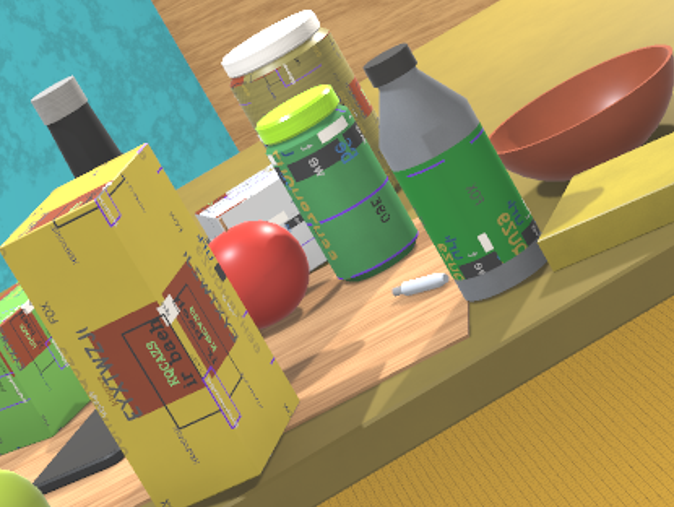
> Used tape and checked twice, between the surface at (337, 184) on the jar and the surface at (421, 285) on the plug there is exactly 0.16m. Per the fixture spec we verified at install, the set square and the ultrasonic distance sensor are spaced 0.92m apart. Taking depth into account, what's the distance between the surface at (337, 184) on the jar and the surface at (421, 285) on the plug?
Based on your figure, 0.16m.
